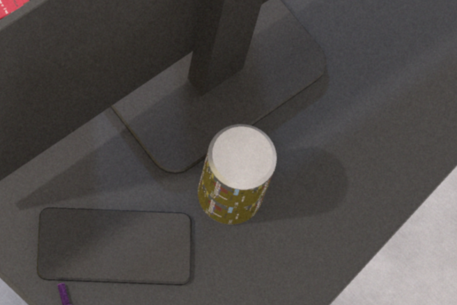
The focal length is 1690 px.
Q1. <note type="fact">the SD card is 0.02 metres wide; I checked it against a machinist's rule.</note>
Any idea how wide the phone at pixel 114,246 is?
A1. ~0.07 metres

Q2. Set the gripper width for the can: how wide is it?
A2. ~0.06 metres

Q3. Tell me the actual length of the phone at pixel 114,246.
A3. ~0.15 metres

